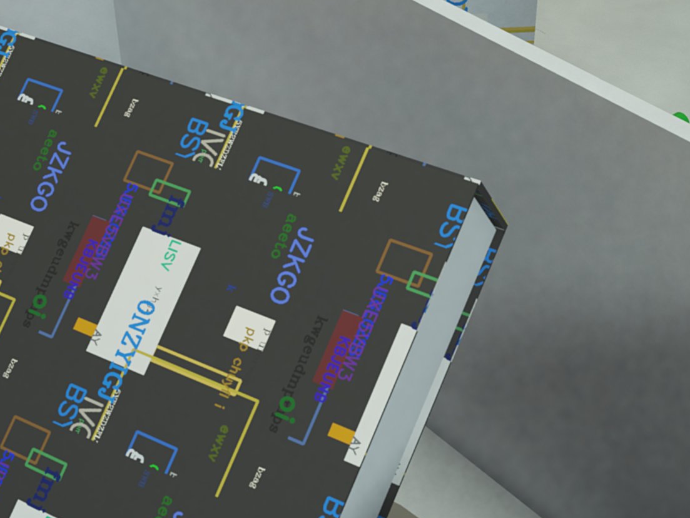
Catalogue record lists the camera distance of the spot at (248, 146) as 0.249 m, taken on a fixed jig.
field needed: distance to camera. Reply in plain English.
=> It's 0.249 m.
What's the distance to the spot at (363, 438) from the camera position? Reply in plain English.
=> 0.227 m from the camera.
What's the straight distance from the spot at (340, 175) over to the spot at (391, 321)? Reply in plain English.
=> I get 0.029 m.
